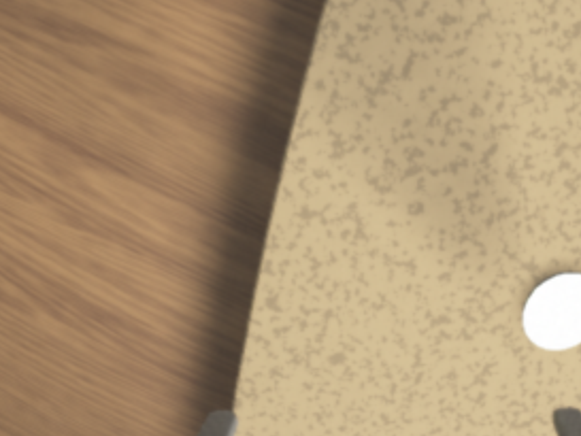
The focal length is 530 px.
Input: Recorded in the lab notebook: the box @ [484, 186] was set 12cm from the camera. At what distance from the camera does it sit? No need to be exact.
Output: 12cm
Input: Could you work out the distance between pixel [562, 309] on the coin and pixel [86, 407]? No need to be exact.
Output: approximately 18cm
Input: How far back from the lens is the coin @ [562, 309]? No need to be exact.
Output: approximately 13cm
